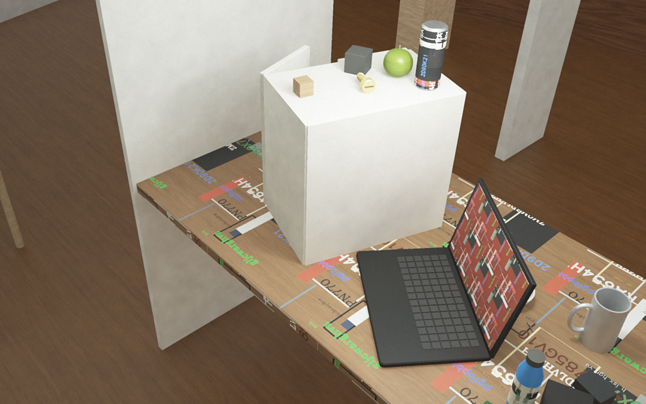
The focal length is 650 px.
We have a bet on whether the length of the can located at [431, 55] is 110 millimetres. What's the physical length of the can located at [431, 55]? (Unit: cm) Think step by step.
Depth ≈ 132.2 cm
Endpoints: (425, 90), (436, 20)
Size in the image = √((436 − 425)² + (90 − 20)²) = 71 px
True size = depth × size in the image ÷ focal length = 132.2 × 71 ÷ 650 = 14.4 cm
